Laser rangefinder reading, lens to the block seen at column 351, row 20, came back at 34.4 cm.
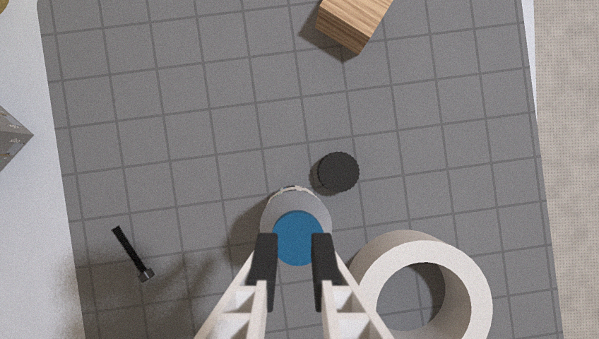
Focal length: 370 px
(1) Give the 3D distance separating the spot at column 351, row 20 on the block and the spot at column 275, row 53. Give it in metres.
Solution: 0.091 m
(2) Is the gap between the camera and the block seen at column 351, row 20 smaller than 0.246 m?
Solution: no
